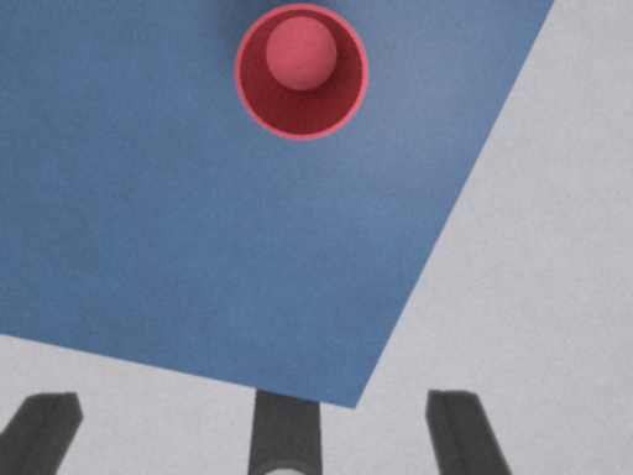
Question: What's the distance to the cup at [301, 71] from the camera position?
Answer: About 408 mm.

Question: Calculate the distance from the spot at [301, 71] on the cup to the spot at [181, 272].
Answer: About 216 mm.

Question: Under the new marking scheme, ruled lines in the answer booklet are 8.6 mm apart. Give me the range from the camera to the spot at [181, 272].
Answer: About 498 mm.

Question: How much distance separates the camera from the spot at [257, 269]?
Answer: About 498 mm.

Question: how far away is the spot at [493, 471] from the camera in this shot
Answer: About 74 mm.

